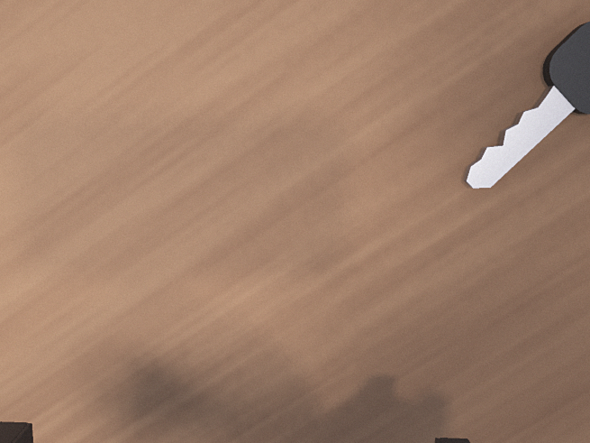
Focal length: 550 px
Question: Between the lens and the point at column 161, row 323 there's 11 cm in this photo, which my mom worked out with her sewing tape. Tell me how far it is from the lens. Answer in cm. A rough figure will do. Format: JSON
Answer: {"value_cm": 11}

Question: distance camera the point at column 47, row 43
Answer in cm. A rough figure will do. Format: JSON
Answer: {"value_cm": 10}

